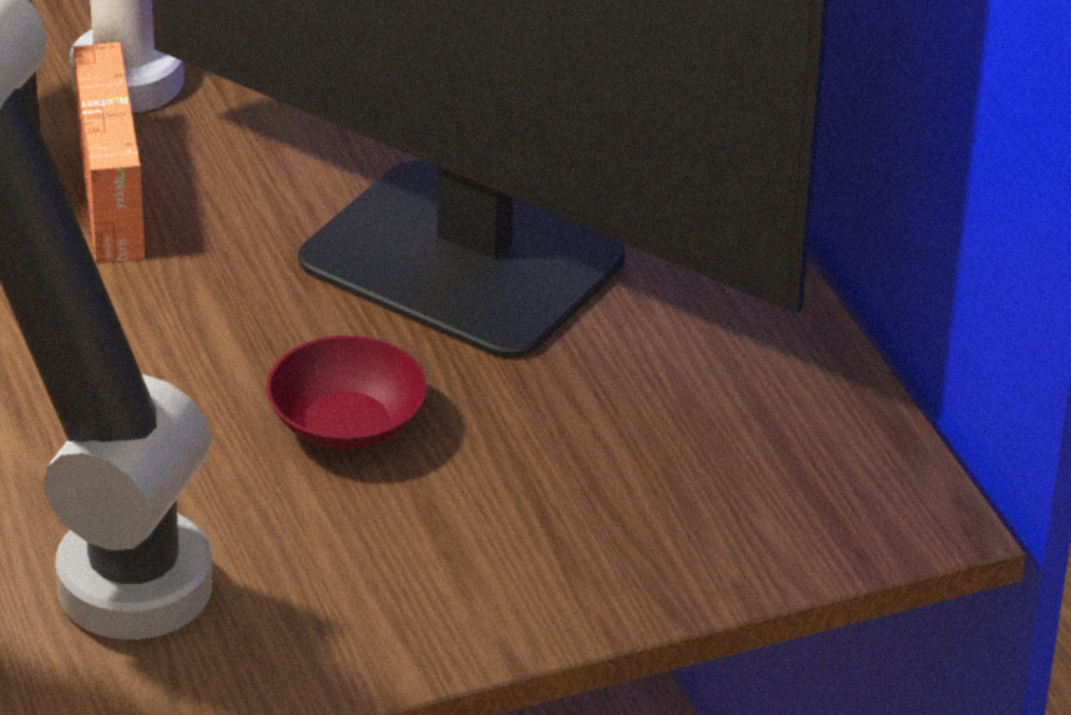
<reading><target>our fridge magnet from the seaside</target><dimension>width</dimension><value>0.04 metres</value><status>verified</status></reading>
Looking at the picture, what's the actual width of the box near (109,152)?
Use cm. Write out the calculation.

Distance from the camera ≈ 288.9 cm
Edge pixels: (81, 156), (137, 148)
Apparent size = √((137 − 81)² + (156 − 148)²) = 57 px
Focal length ≈ 3710 px
Real size = distance from the camera × apparent size / focal length = 288.9 × 57 / 3710 = 4.4 cm
